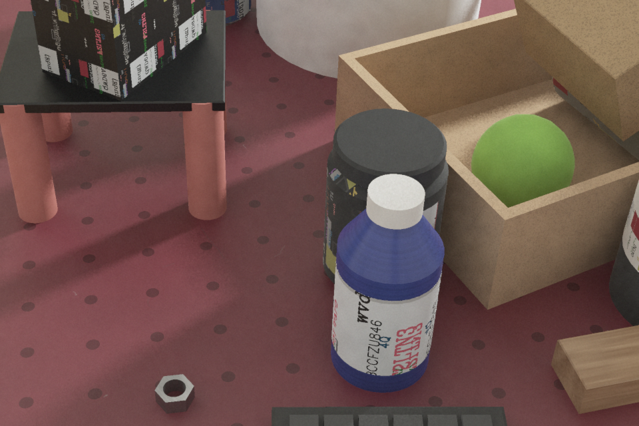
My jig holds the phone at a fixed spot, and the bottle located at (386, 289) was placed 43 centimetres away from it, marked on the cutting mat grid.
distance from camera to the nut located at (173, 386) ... 47 centimetres.
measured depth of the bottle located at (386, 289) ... 43 centimetres.
